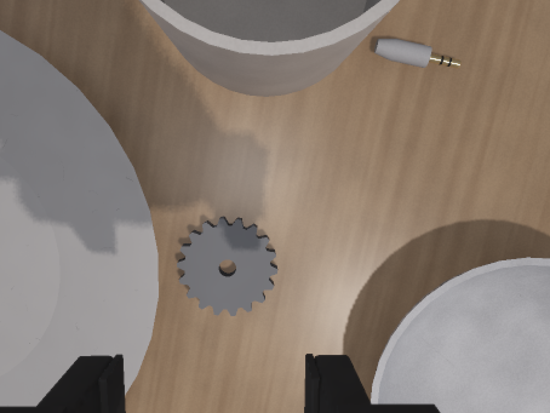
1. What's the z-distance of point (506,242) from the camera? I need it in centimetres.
23 cm
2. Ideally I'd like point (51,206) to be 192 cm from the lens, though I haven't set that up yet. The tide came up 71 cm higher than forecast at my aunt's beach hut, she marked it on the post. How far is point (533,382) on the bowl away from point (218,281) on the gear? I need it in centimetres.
15 cm
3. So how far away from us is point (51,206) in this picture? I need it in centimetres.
22 cm
